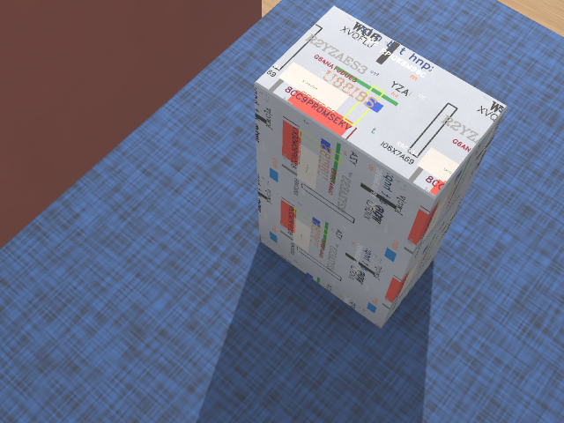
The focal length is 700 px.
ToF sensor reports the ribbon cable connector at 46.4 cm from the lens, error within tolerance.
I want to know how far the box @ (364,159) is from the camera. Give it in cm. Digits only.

30.2

